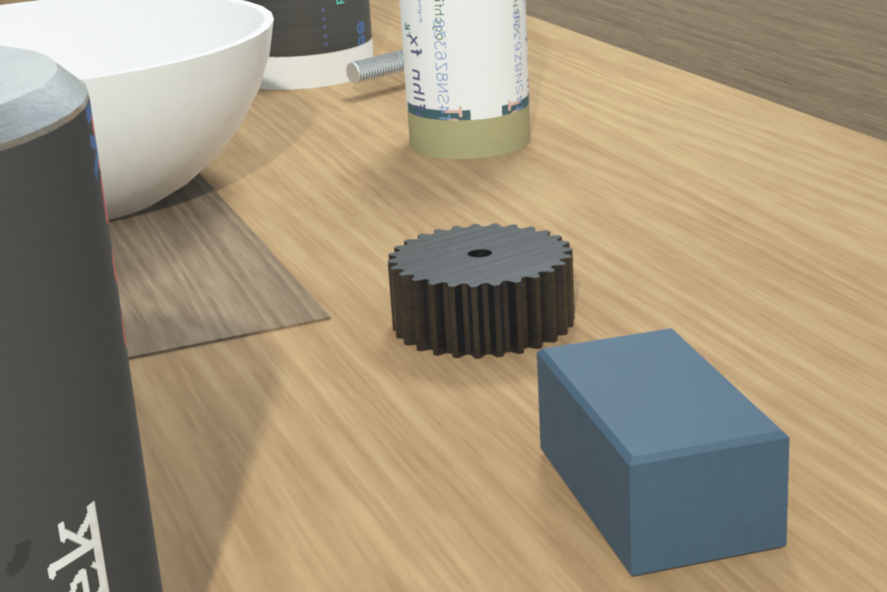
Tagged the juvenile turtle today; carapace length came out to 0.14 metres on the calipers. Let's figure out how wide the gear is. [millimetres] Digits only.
49
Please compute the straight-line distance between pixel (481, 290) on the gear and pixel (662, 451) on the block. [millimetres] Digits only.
113
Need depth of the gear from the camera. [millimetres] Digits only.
384
